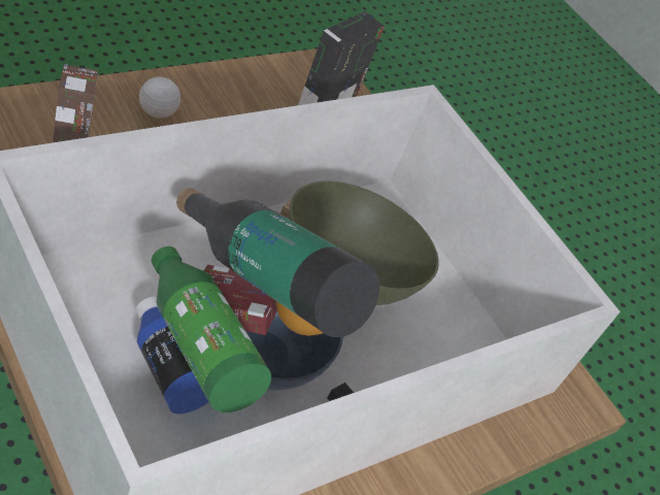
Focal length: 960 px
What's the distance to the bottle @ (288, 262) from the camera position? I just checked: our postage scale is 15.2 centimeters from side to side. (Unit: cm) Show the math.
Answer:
Physical span ≈ 7.3 cm
Endpoints: (254, 285), (295, 223)
Span in pixels = √((295 − 254)² + (285 − 223)²) = 74 px
Distance from the camera = focal length × physical span / span in pixels = 960 × 7.3 / 74 = 94.7 cm
